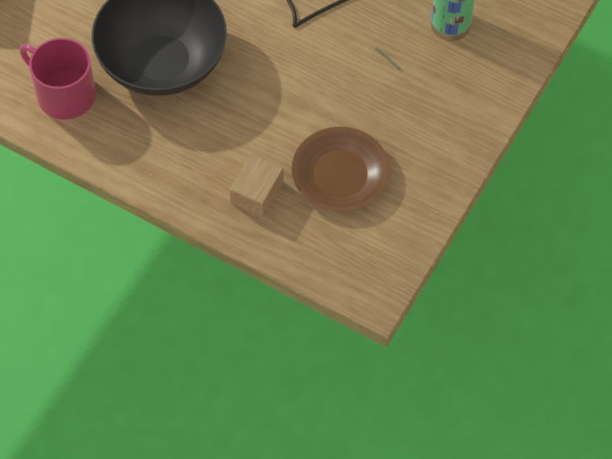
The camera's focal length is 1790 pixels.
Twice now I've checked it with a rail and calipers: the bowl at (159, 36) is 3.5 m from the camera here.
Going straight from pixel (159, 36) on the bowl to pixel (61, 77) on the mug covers 0.21 m.
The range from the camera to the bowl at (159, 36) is 3.5 m.
